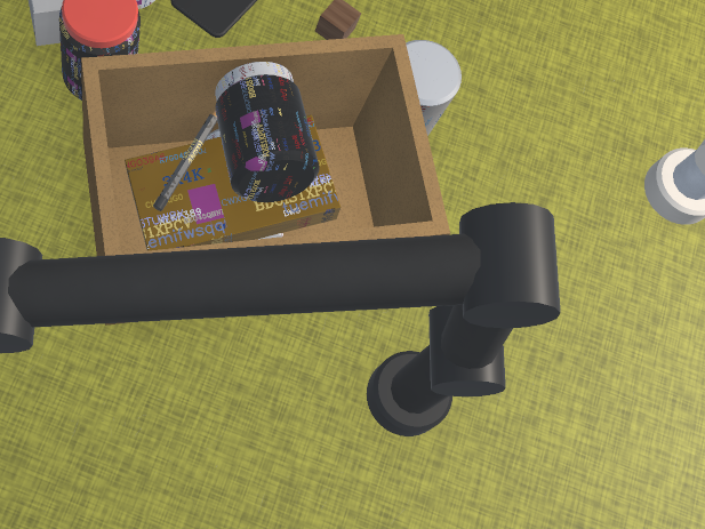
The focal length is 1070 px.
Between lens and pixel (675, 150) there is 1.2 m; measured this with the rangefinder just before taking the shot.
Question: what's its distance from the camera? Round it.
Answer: 1.2 m.

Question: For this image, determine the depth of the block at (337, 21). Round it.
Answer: 1.16 m.

